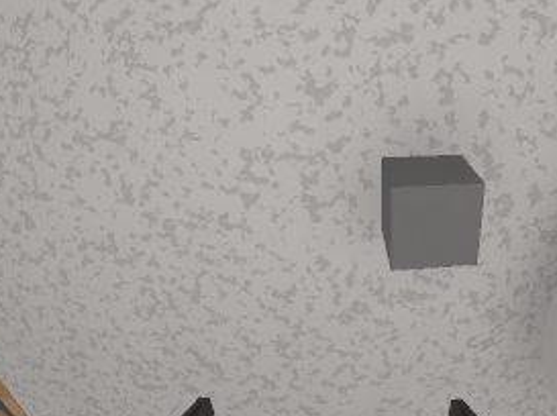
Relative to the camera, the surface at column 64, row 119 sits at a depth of 18 cm.
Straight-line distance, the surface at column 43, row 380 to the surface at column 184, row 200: 17 cm.
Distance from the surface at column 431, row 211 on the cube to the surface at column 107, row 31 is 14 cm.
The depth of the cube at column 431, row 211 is 14 cm.
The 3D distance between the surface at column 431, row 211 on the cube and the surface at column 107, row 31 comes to 14 cm.
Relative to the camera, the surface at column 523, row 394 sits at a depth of 22 cm.
